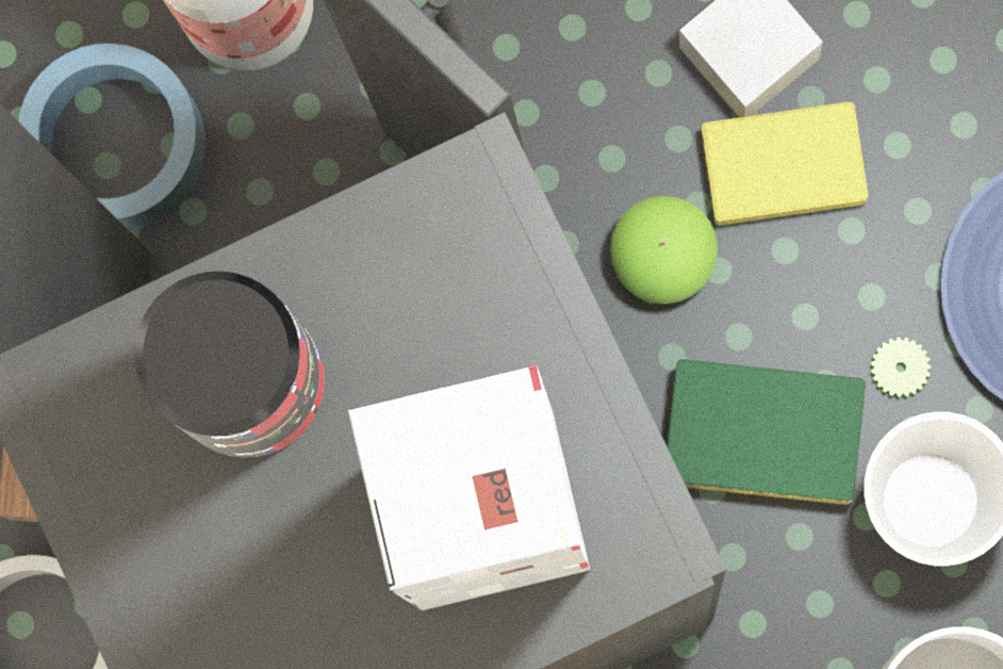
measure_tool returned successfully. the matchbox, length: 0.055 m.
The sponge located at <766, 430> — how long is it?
0.11 m
